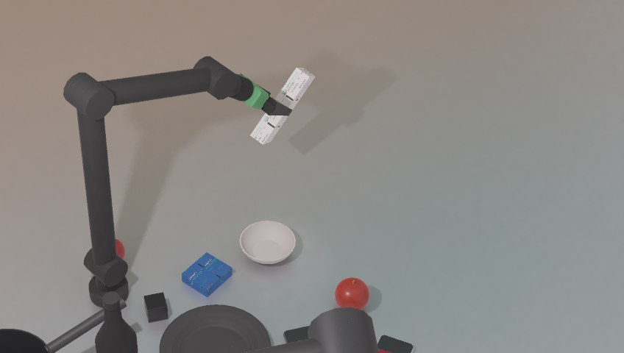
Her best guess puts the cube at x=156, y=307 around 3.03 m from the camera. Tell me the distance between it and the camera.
2.3 m.
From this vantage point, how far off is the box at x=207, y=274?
2.39 m.
